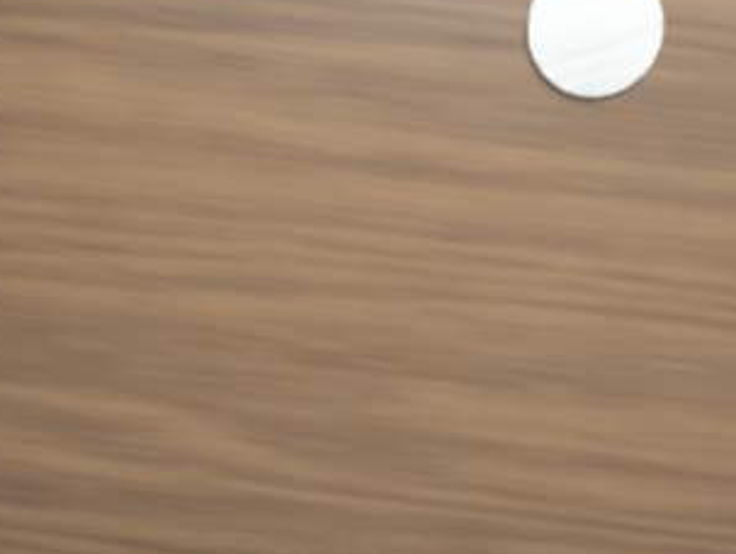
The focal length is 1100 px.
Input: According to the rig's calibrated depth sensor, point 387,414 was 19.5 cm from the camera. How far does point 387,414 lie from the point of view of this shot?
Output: 19.5 cm
